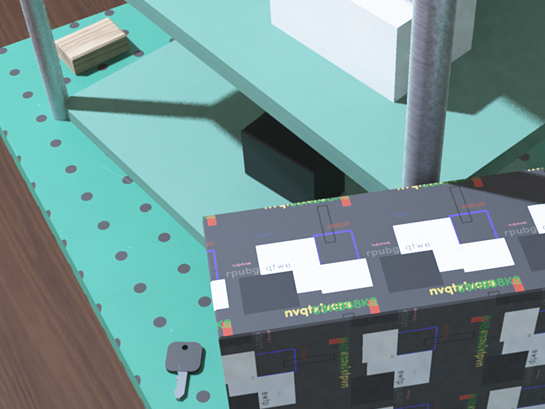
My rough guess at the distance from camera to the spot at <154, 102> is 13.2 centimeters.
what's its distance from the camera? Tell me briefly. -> Approximately 78.8 centimeters.
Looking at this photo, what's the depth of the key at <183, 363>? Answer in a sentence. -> Its depth is about 63.8 centimeters.
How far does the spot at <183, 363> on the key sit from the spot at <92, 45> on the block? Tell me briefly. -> Just about 30.9 centimeters.
